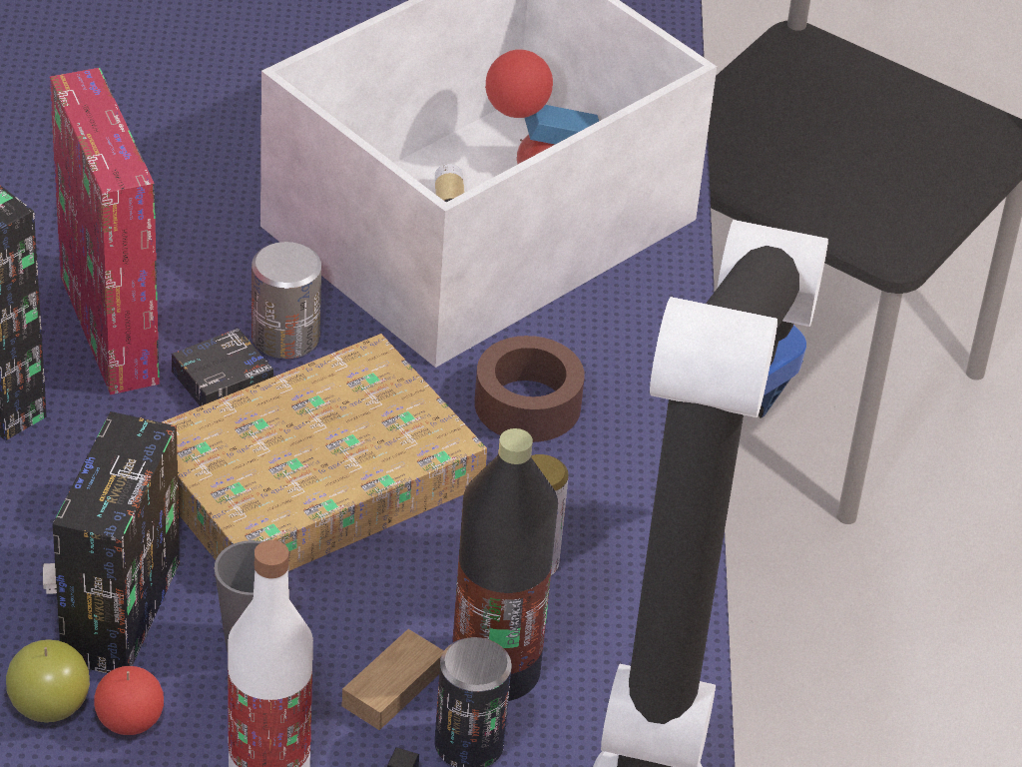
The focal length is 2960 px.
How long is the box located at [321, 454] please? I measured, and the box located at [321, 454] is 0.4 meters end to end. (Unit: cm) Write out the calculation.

True size = 40.0 cm (from the question)
So the length is 40.0 cm.
